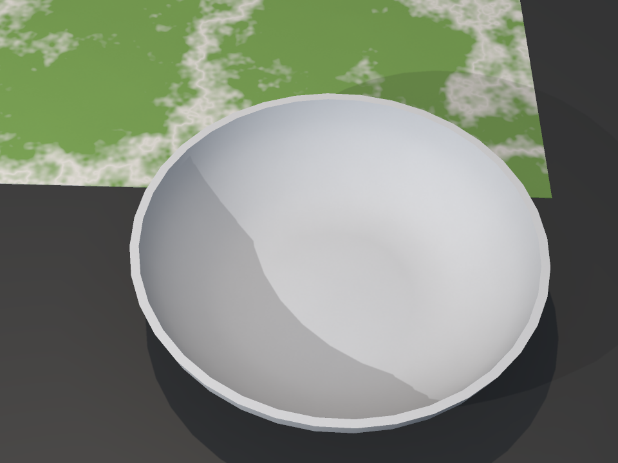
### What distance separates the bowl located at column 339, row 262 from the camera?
Roughly 41.7cm.

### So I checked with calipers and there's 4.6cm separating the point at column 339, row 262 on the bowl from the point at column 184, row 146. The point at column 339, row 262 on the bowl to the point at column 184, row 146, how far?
That's given as 4.6cm.

